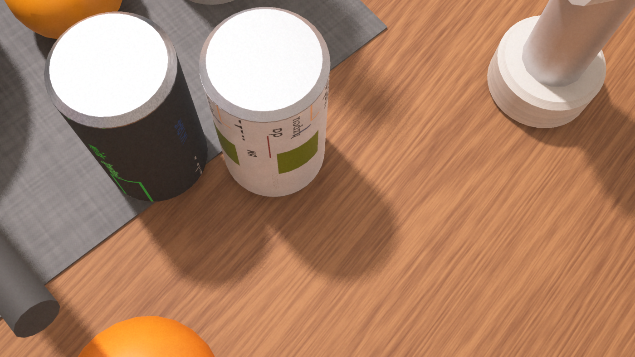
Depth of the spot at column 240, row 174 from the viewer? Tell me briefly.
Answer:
16.5 inches or so.
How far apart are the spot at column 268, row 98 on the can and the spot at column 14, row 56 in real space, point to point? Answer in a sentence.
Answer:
I'd say 9.5 inches.
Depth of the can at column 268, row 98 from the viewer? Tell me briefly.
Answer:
Roughly 13.2 inches.
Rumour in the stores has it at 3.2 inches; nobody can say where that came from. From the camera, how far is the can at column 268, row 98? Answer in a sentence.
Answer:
The can at column 268, row 98 sits about 13.2 inches away.
